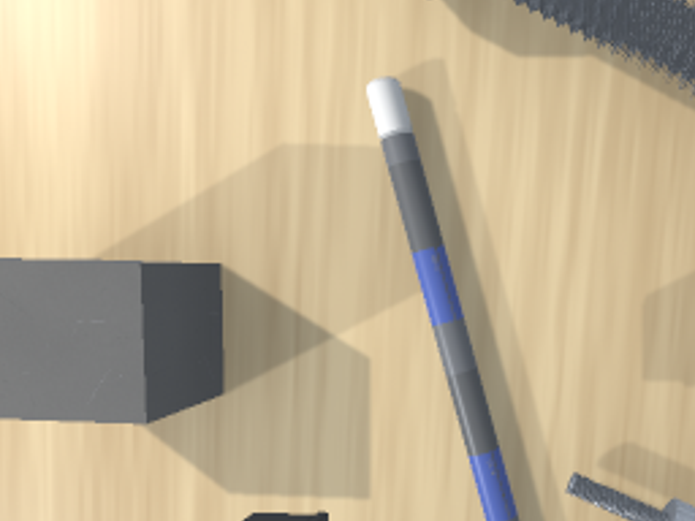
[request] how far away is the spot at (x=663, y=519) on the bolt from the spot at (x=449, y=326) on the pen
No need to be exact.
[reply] 0.07m.
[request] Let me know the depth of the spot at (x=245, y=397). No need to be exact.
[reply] 0.19m.
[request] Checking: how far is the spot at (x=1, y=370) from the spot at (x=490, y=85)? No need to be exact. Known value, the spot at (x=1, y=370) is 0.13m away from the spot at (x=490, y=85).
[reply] 0.13m.
